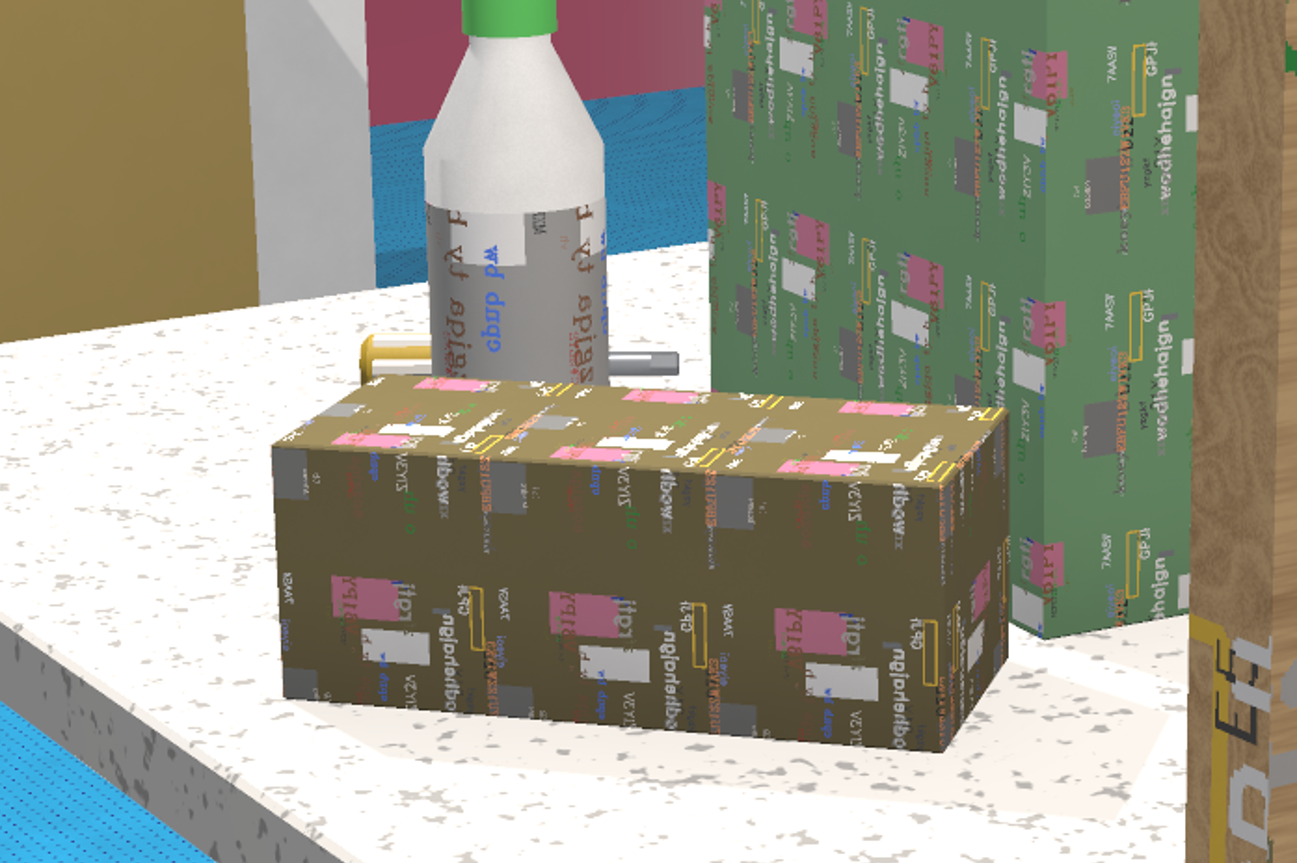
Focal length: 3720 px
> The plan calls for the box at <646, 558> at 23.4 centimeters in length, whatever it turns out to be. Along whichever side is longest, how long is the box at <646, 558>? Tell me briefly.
Somewhere around 19.9 centimeters.
